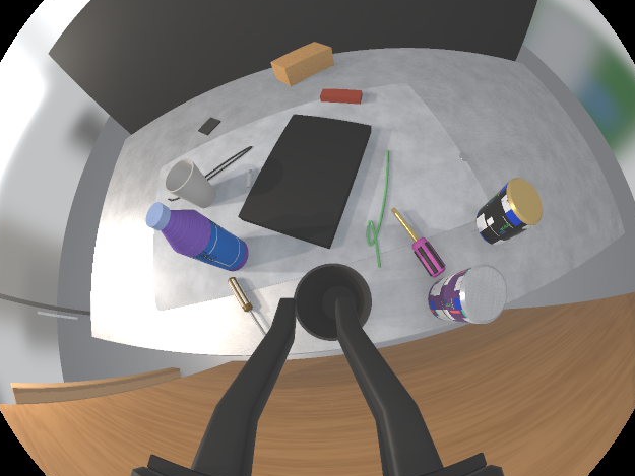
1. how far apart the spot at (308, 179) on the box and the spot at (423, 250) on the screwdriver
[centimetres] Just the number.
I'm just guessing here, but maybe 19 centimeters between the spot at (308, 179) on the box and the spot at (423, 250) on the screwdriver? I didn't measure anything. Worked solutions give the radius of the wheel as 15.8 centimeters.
22
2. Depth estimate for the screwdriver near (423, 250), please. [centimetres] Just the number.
30.5
